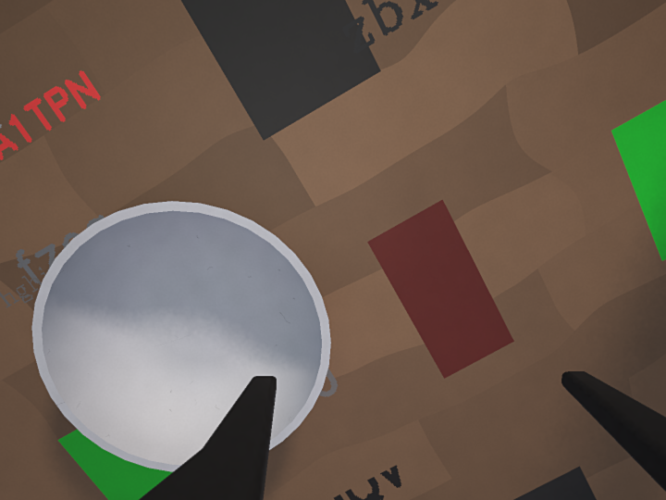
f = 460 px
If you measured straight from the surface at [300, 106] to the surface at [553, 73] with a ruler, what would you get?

Just about 9.3cm.

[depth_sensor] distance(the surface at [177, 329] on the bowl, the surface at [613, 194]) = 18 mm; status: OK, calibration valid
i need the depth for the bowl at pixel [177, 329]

17.8cm, roughly.

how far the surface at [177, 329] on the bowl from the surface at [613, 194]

About 17.7cm, going by the photo. Is 18 mm a typo?

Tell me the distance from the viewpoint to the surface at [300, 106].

It's roughly 16.5cm from the lens.

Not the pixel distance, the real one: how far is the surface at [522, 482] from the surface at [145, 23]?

Around 24.1cm.

